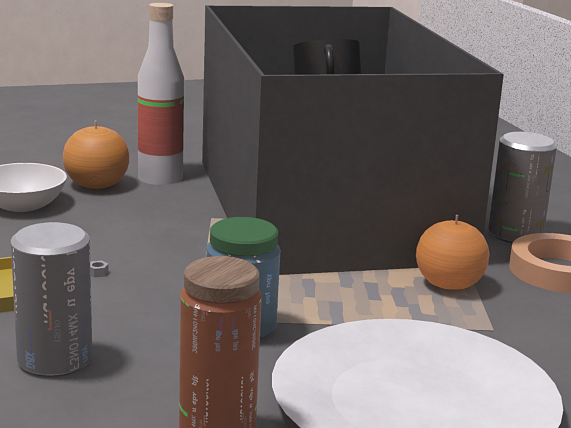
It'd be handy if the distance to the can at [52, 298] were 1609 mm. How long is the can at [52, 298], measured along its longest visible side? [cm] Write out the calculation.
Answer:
Distance from the camera ≈ 90.9 cm
Edge pixels: (49, 222), (56, 376)
Span in the image = √((56 − 49)² + (376 − 222)²) = 154 px
Focal length ≈ 1050 px
True span = distance from the camera × span in the image ÷ focal length = 90.9 × 154 ÷ 1050 = 13.3 cm
